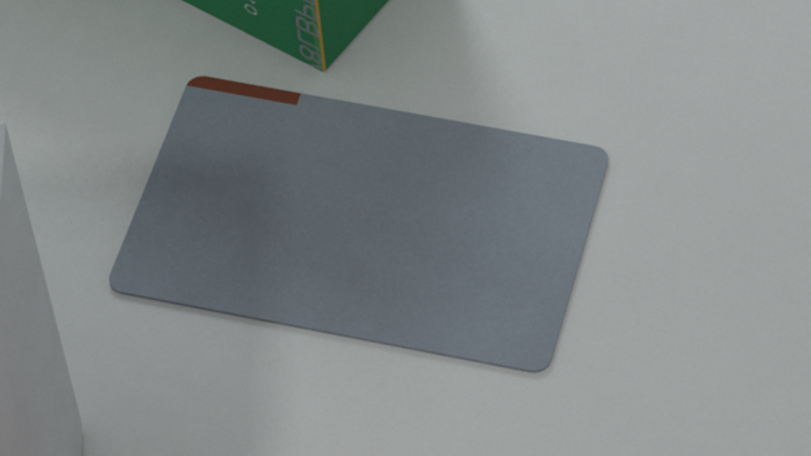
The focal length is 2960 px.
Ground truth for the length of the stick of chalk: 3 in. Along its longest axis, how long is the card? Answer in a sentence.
The longest visible dimension of the card is 3.4 in.
